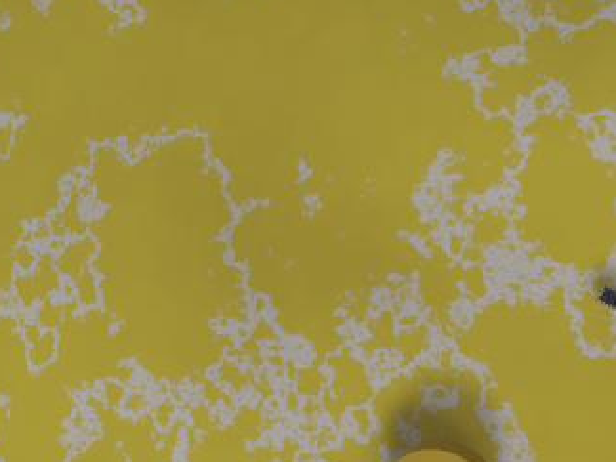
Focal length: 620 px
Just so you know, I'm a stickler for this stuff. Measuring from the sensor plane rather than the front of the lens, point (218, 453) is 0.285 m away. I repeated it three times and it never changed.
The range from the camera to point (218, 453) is 0.285 m.
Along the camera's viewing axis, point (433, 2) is 0.277 m out.
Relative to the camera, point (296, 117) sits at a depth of 0.295 m.
